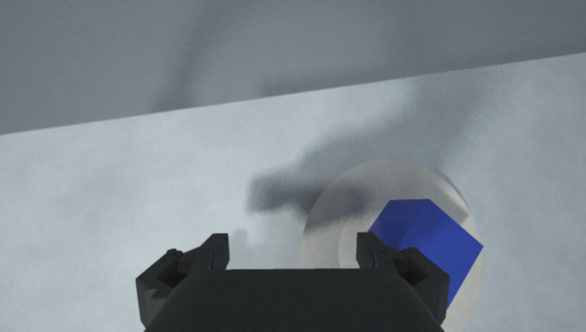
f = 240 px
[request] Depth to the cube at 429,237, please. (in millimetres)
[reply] 162
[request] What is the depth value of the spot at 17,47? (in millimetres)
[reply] 990
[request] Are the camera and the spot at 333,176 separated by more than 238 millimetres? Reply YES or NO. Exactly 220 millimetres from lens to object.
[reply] NO
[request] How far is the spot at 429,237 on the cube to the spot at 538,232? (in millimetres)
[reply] 173
